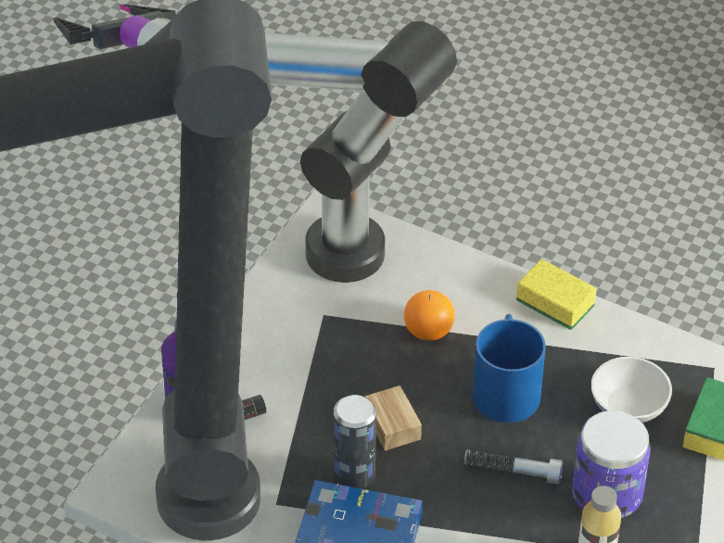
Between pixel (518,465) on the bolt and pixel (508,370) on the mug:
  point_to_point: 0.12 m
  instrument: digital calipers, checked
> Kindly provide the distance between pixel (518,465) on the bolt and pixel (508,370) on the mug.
0.12 m.
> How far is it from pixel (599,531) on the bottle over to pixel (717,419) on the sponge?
0.27 m.
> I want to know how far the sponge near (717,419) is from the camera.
2.89 m.
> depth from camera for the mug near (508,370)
2.86 m.
